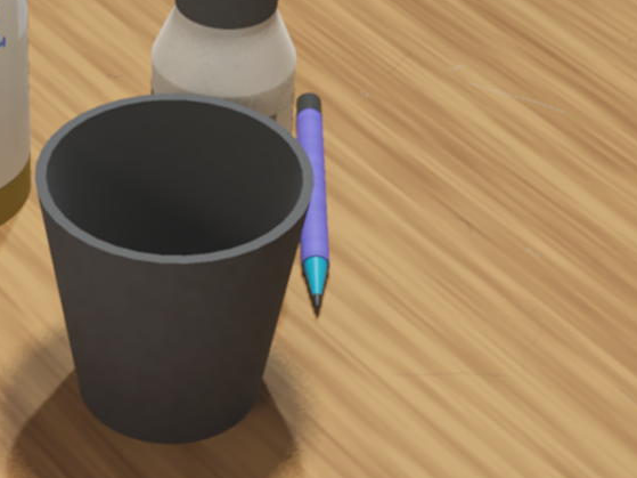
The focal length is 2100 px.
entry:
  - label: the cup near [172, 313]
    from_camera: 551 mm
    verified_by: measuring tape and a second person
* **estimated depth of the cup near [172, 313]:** 551 mm.
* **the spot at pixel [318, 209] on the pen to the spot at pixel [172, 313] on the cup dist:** 125 mm.
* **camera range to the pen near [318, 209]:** 666 mm.
